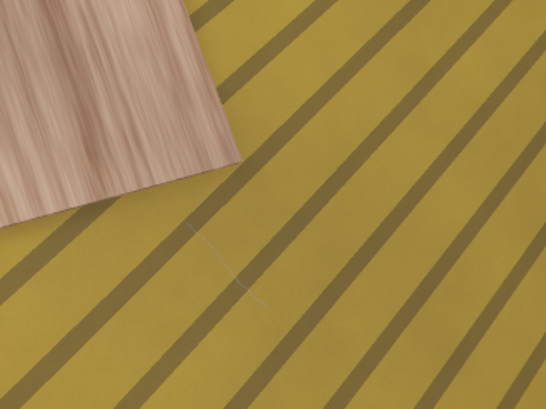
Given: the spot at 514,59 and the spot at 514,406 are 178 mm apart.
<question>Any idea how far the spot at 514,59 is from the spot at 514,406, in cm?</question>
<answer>17.8 cm.</answer>
